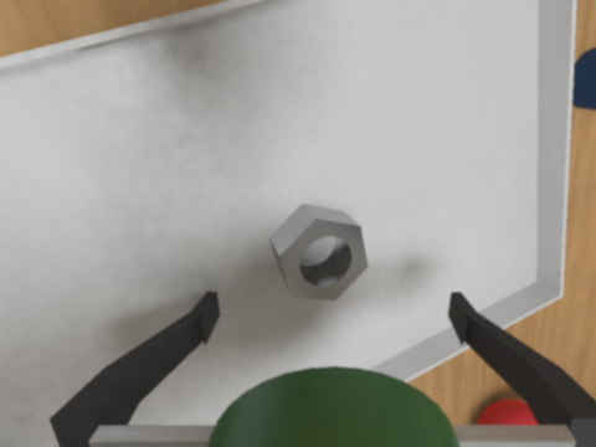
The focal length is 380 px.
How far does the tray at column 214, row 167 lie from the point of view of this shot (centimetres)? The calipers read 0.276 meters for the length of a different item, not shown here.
Around 16.3 centimetres
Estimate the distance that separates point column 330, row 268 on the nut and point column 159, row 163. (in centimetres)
Around 8.9 centimetres
